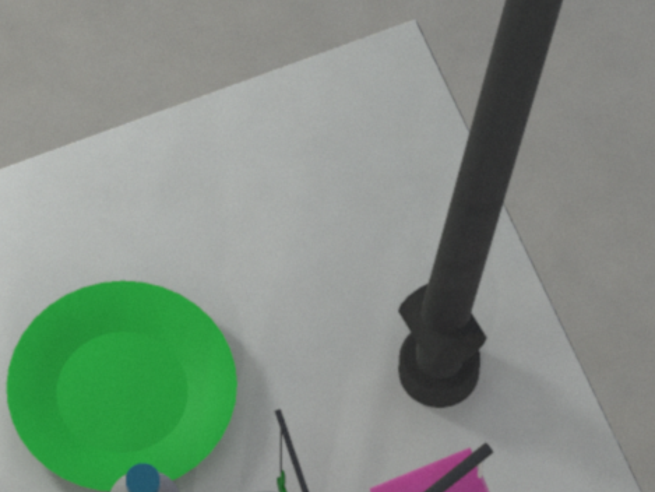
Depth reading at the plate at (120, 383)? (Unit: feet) approx. 13 feet
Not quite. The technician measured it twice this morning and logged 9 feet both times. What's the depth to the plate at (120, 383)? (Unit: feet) 9 feet
